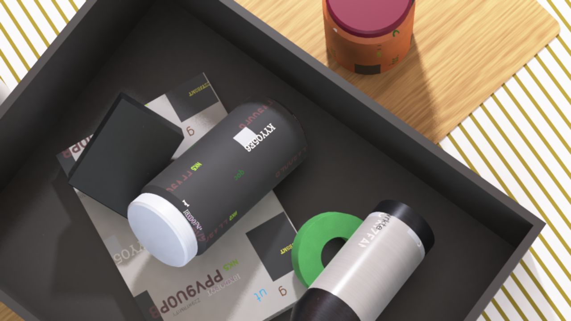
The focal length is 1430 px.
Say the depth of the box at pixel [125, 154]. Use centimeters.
It's 116.1cm away.
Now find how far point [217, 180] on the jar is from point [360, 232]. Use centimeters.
It's about 12cm.
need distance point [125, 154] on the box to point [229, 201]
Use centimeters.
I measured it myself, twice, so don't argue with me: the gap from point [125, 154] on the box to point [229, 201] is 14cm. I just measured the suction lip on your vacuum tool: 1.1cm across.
I'll go with the given 14cm.
